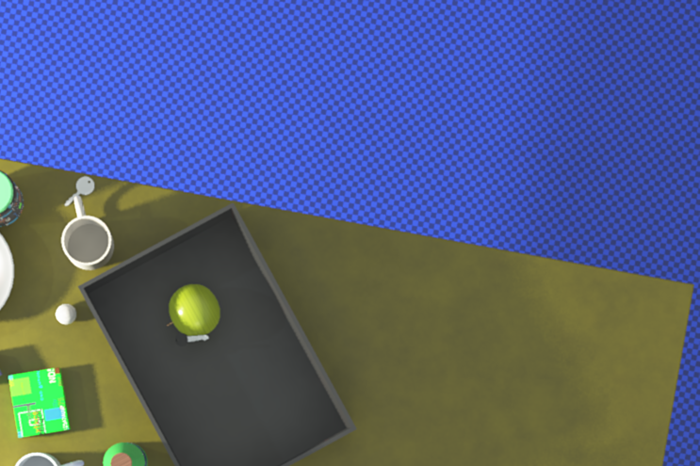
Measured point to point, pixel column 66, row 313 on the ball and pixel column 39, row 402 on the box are 0.14 metres apart.
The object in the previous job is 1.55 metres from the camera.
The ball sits 3.24 metres from the camera.
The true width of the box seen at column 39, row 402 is 0.08 metres.
